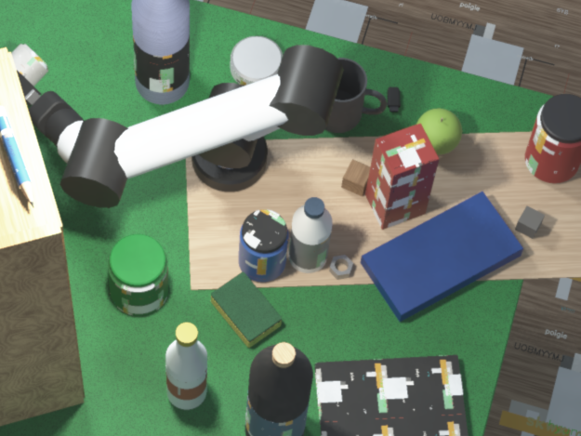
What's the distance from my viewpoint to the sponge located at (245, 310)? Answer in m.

2.97 m

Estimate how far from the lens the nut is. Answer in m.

3.03 m

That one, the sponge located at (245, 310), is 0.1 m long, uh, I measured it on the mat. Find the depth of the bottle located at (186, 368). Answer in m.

2.74 m

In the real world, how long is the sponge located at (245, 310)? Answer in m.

0.1 m

